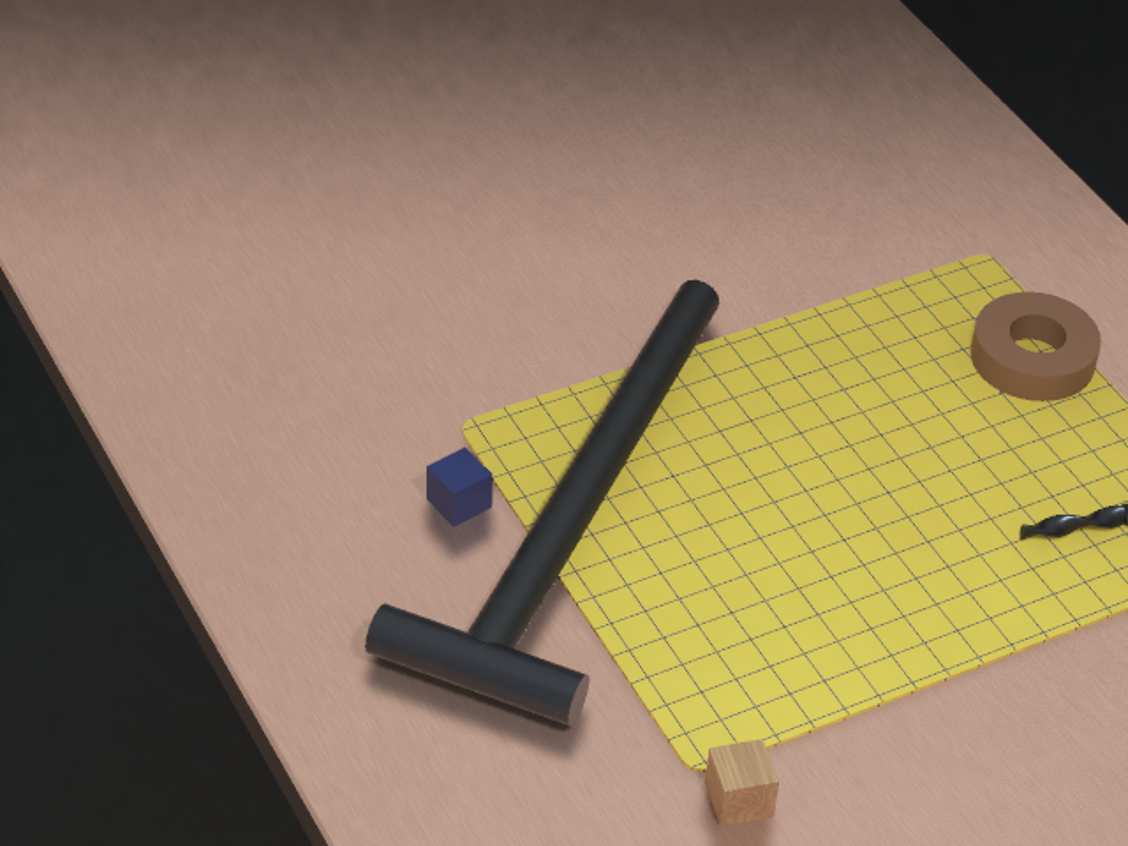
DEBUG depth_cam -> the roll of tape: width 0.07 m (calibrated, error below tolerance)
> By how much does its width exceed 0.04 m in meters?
0.03 m
